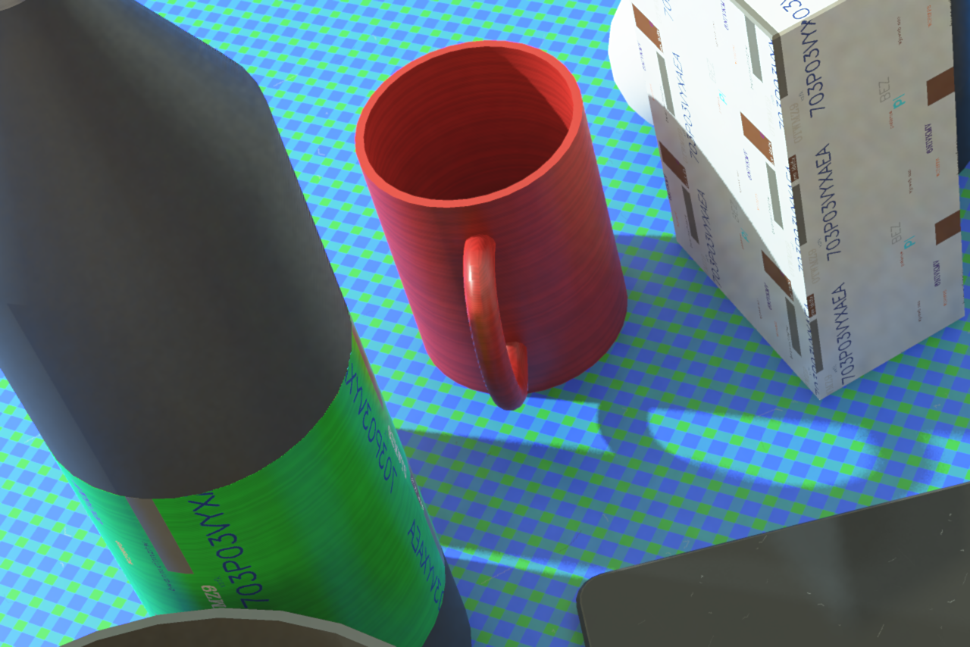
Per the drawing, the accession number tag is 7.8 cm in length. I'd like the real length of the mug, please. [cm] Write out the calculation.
Depth ≈ 72.0 cm
Endpoints: (442, 48), (561, 384)
Size in the image = √((561 - 442)² + (384 - 48)²) = 356 px
Focal length ≈ 2110 px
Real size = depth · size in the image / focal length = 72.0 · 356 / 2110 = 12.1 cm
